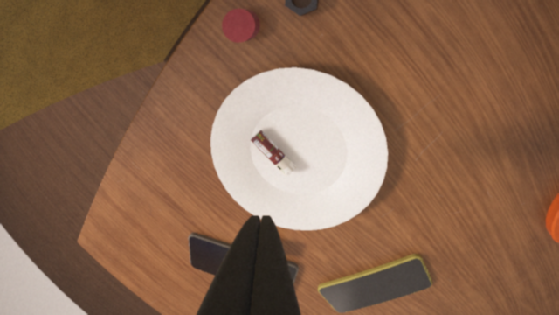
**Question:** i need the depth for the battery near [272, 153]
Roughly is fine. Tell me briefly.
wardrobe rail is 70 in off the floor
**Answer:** Somewhere near 11 in.

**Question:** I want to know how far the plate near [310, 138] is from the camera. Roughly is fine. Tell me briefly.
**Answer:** 11 in.

